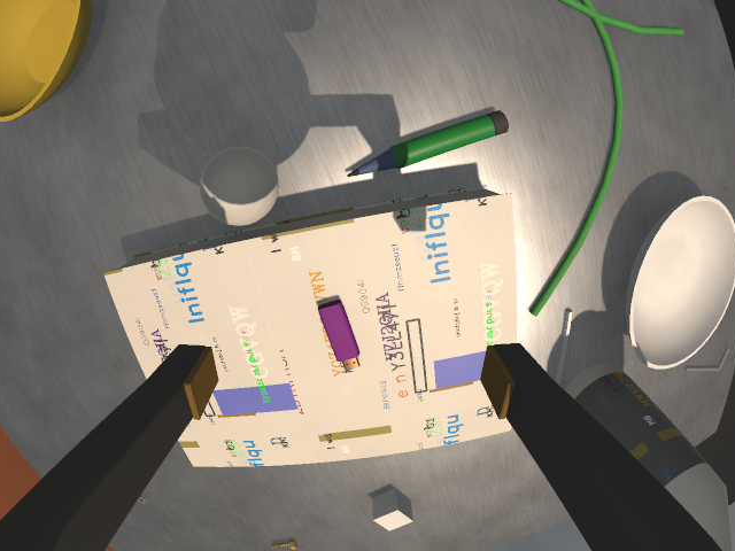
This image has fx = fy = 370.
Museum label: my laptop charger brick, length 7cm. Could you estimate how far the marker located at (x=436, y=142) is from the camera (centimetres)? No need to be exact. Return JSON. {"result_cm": 18}
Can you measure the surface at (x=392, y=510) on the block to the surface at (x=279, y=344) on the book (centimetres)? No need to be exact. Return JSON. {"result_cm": 18}
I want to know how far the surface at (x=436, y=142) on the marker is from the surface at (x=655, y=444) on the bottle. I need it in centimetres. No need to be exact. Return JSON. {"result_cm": 21}
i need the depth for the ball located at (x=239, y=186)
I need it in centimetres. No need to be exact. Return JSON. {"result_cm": 16}
